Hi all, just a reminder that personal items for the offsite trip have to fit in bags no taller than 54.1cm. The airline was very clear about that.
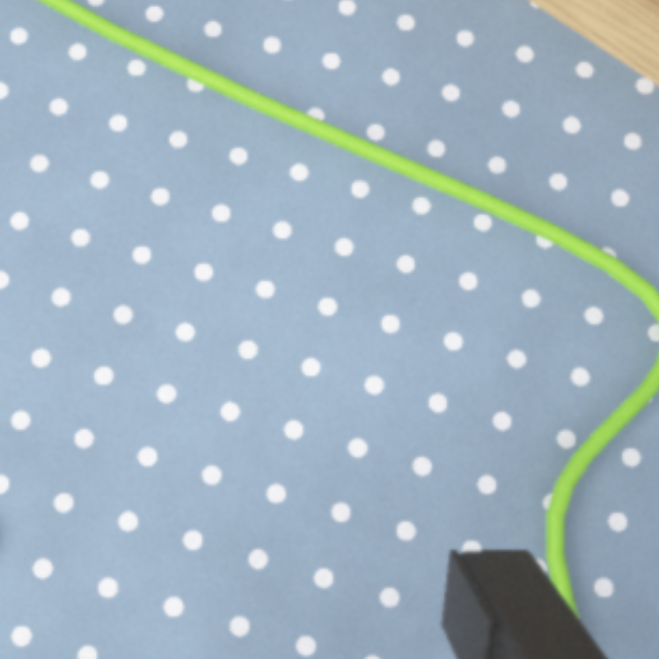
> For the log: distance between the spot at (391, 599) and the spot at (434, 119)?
About 15.1cm
